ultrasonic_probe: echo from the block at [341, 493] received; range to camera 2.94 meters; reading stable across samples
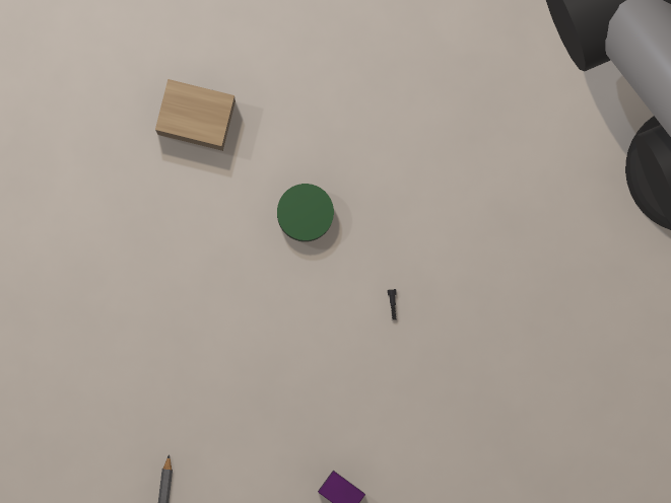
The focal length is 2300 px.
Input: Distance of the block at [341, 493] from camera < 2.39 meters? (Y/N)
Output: N
